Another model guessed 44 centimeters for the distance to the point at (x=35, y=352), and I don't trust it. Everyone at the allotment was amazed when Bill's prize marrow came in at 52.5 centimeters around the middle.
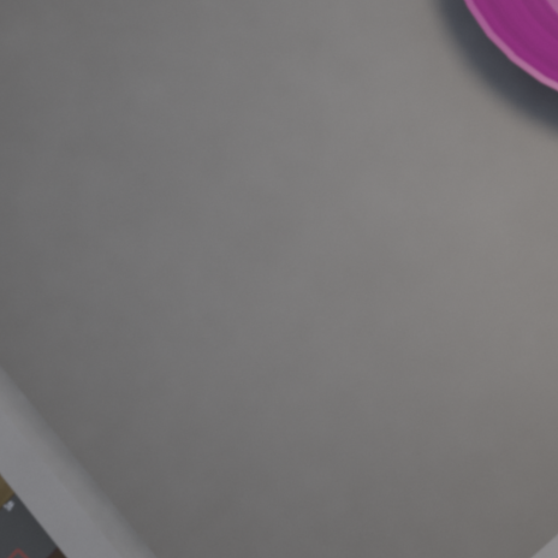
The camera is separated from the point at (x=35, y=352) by 60.7 centimeters.
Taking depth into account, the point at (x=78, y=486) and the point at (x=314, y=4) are 27.9 centimeters apart.
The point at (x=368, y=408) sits 59 centimeters from the camera.
